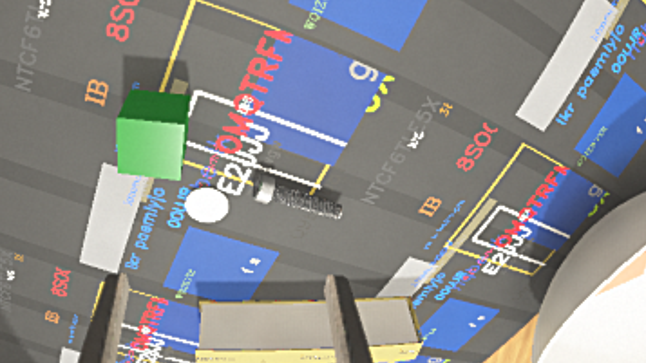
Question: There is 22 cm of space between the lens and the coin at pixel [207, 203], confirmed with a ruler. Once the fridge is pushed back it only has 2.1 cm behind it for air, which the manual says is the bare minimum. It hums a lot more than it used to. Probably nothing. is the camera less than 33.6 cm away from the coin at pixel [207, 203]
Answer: Yes

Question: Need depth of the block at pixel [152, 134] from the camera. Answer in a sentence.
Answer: The block at pixel [152, 134] is at a depth of 16.8 cm.

